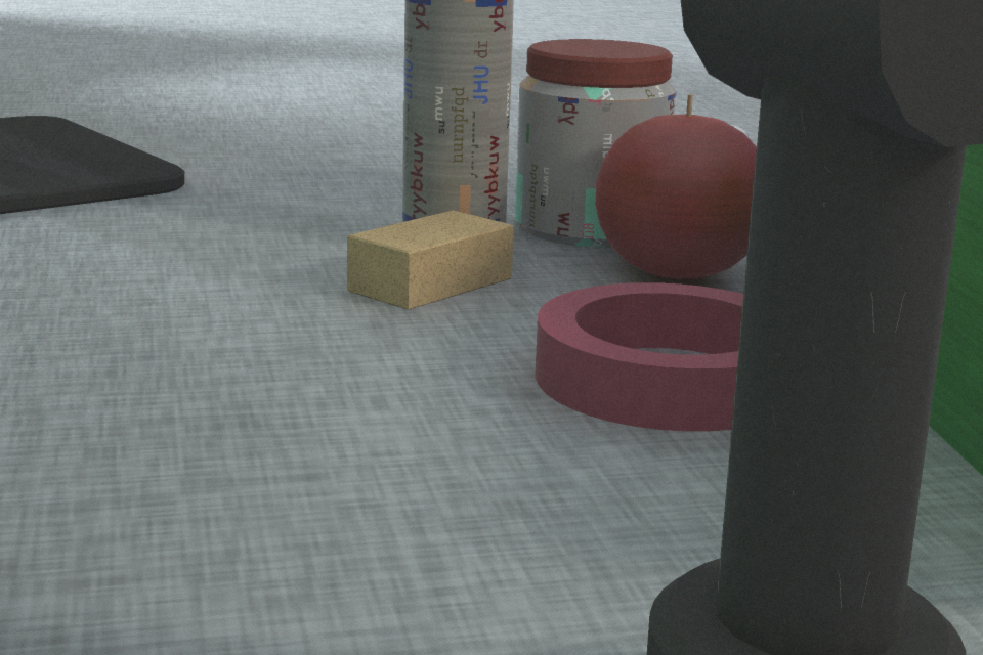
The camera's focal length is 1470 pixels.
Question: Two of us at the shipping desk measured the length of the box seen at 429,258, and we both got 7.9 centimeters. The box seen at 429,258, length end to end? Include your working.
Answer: Actual size ≈ 7.9 cm (from the question)
So the length is 7.9 cm.
